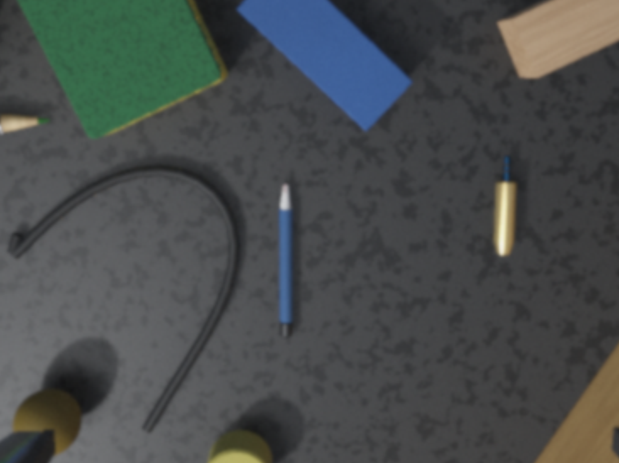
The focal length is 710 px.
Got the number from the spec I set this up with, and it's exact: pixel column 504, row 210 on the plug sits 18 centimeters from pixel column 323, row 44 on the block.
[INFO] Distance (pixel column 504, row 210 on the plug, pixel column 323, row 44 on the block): 18 centimeters
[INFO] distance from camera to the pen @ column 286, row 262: 53.5 centimeters
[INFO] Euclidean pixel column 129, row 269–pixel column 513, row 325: 30 centimeters
